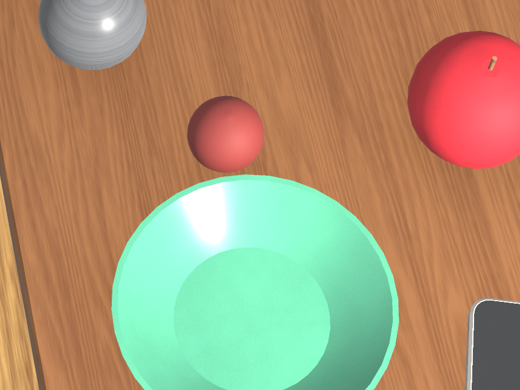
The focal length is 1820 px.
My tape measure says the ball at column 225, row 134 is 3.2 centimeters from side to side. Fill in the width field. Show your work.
Physical size: about 3.2 cm (given)
There's nothing to calculate: the width is 3.2 cm.
